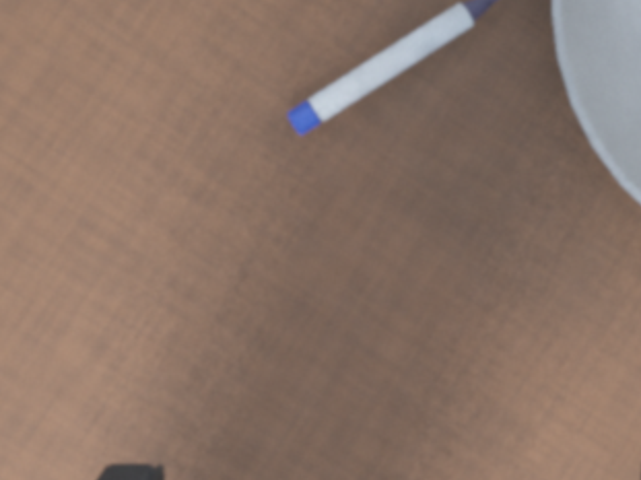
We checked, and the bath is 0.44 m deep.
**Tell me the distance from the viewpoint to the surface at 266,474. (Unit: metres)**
0.36 m

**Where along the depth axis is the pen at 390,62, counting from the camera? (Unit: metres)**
0.33 m

